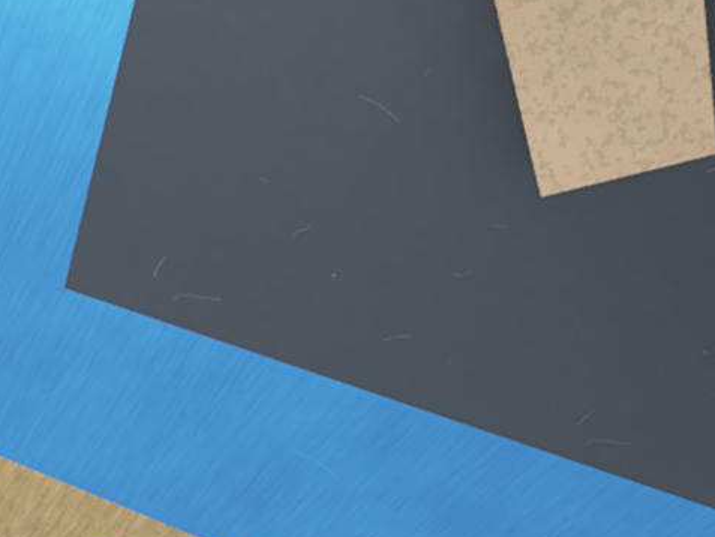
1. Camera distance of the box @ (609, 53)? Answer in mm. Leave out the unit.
269
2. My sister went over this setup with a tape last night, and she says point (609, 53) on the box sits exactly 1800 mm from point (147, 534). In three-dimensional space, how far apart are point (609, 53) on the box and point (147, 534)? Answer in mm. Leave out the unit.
1800
